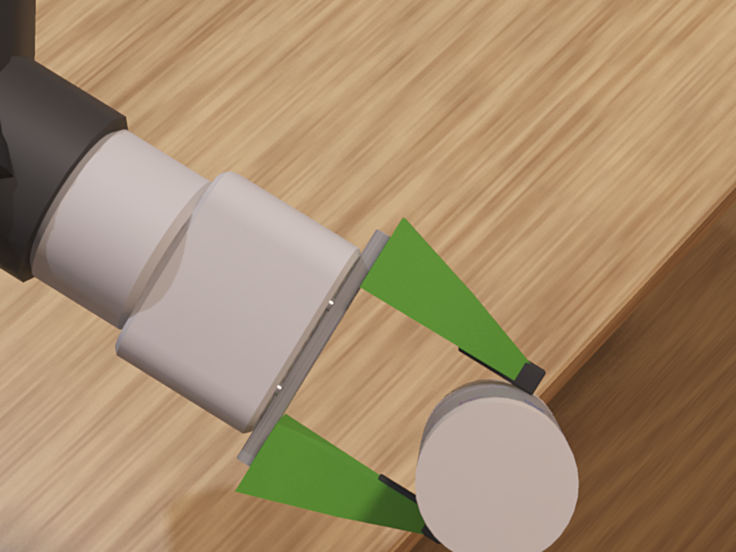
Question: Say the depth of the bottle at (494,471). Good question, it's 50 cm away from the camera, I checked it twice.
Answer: 50 cm

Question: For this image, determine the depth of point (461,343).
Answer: 54.9 cm

